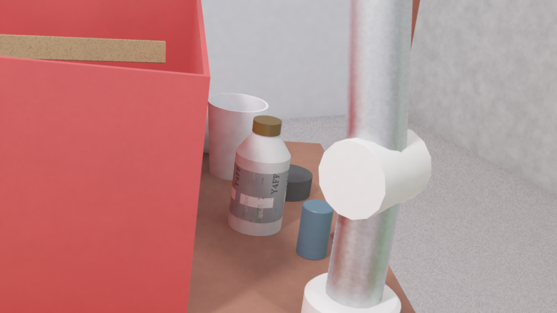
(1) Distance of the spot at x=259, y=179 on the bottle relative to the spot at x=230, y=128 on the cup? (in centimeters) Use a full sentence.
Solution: The spot at x=230, y=128 on the cup and the spot at x=259, y=179 on the bottle are 14.2cm apart.
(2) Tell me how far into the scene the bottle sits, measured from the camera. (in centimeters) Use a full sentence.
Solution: The camera sees the bottle at a depth of 84.1cm.
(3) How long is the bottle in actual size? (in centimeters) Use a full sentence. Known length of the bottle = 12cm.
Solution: Along its longest axis, the bottle measures 12cm.
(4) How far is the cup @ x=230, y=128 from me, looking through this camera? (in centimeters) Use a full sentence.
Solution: The range from the camera to the cup @ x=230, y=128 is 91.2cm.
